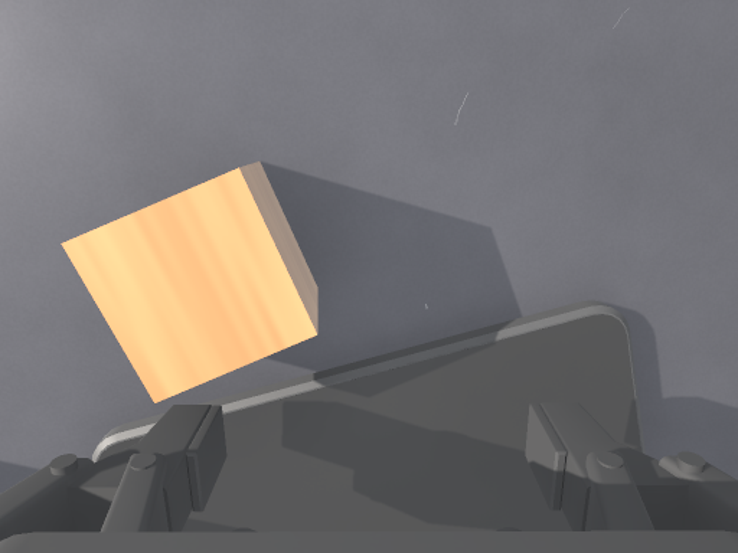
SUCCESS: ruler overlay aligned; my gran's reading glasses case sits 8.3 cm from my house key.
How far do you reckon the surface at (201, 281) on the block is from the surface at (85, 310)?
5.6 cm.
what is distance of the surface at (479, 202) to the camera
14.5 cm.
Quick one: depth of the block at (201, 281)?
10.6 cm.
